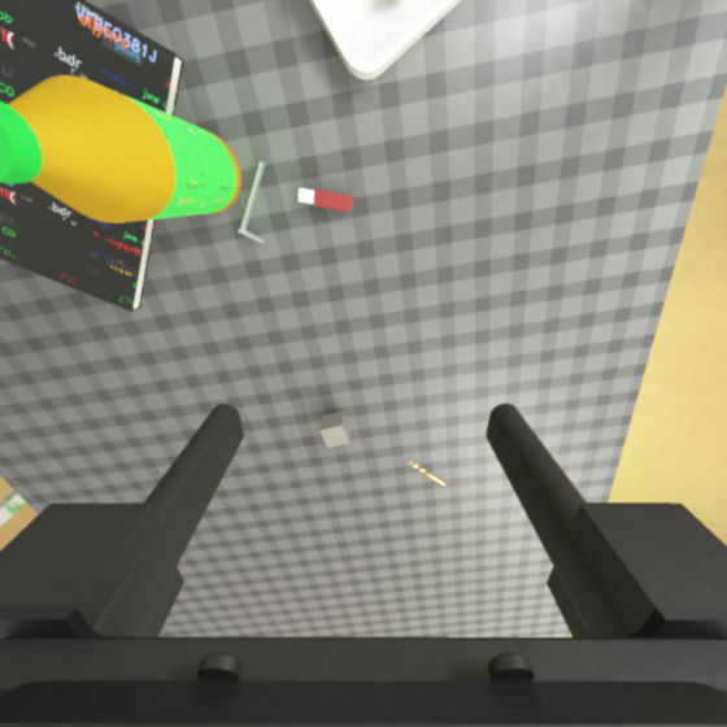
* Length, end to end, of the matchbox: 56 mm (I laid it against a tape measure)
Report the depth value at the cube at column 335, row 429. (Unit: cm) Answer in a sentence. The camera is separated from the cube at column 335, row 429 by 41.6 centimetres.
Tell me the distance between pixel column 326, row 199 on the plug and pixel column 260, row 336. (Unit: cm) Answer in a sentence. Between pixel column 326, row 199 on the plug and pixel column 260, row 336, the distance is 17.5 centimetres.
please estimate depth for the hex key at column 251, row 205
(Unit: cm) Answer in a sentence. The camera is separated from the hex key at column 251, row 205 by 31.7 centimetres.
